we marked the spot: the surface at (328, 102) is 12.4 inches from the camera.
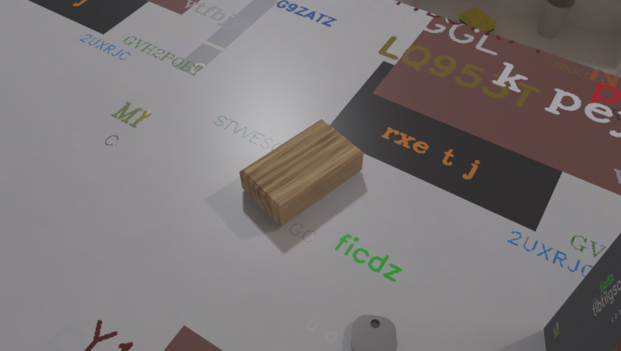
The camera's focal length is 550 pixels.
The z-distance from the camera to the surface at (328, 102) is 12.4 inches.
